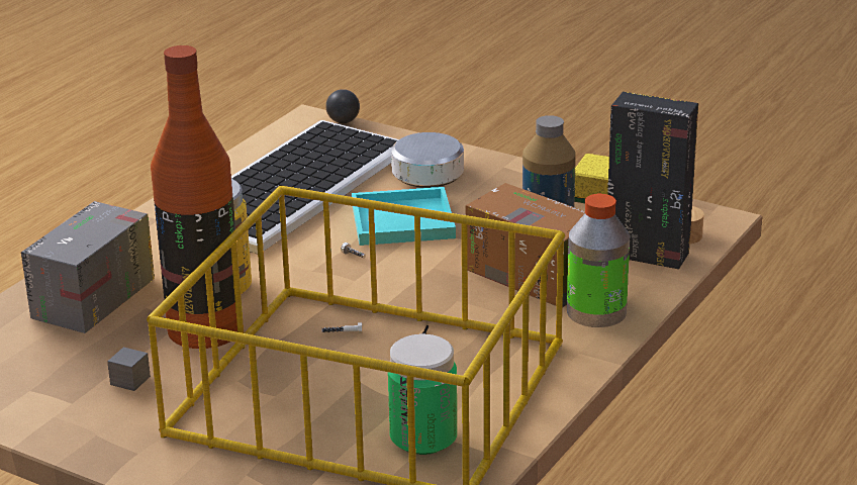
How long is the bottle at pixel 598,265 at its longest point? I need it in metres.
0.14 meters

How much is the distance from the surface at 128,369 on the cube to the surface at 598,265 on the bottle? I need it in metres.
0.47 meters

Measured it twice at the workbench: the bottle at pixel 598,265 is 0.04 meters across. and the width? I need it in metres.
0.04 meters

